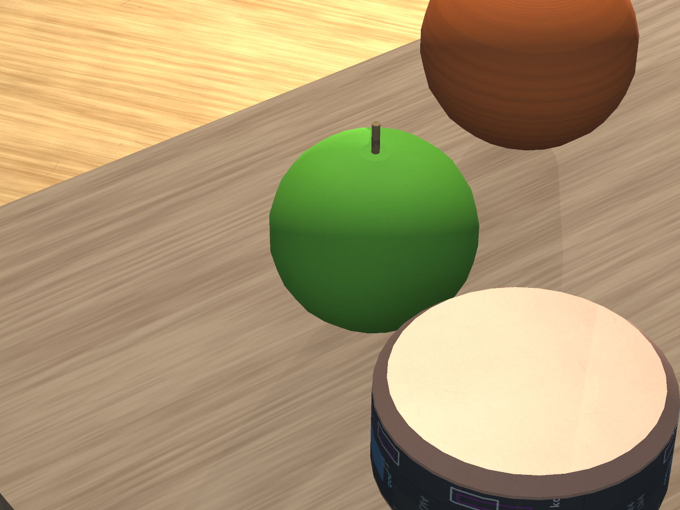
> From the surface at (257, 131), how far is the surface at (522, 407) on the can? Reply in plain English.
Close to 0.197 m.
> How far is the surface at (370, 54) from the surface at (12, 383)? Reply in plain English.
Around 0.786 m, point to point.
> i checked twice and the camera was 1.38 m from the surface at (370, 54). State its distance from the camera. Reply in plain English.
From what you told me, 1.38 m.
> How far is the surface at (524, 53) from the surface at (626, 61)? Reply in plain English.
0.039 m
